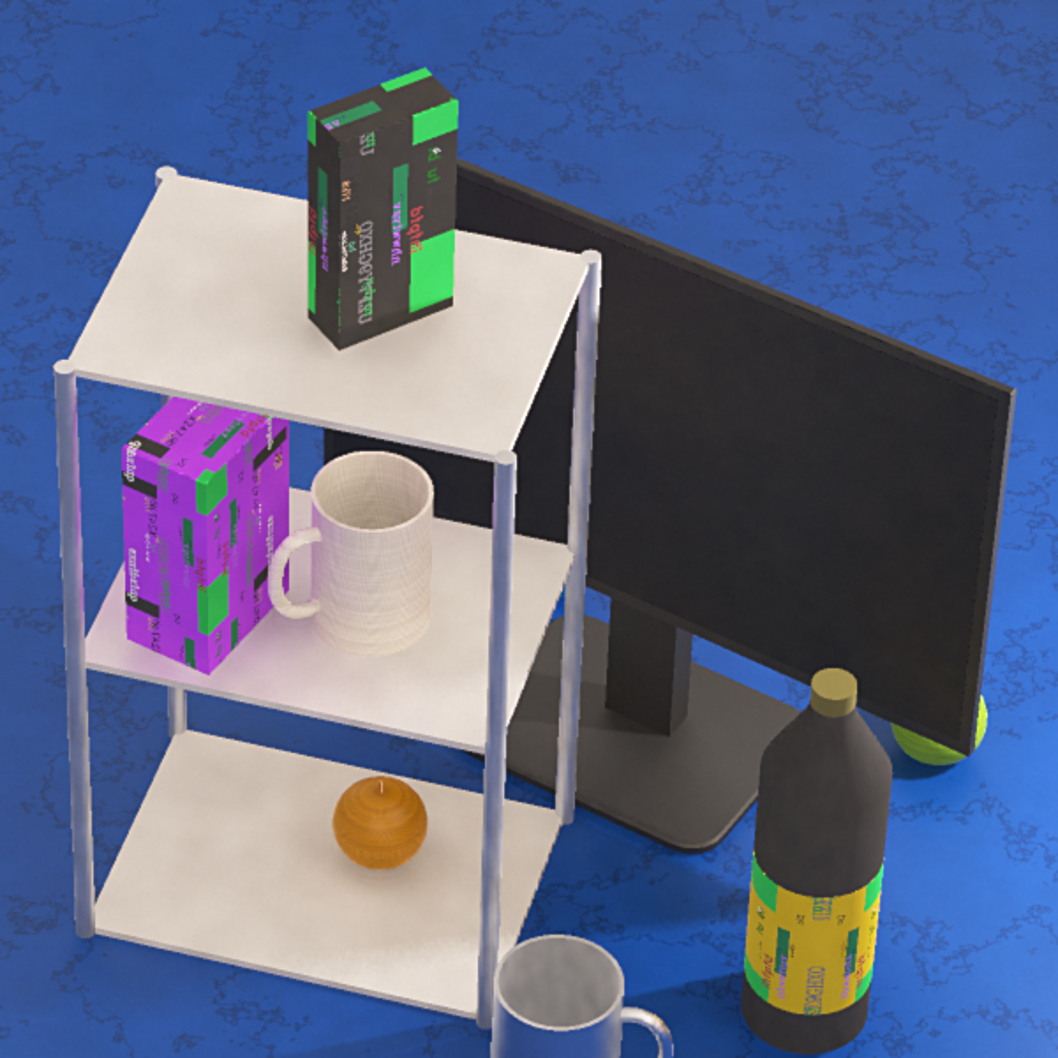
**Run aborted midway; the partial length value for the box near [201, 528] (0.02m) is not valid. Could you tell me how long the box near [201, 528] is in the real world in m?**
0.19m

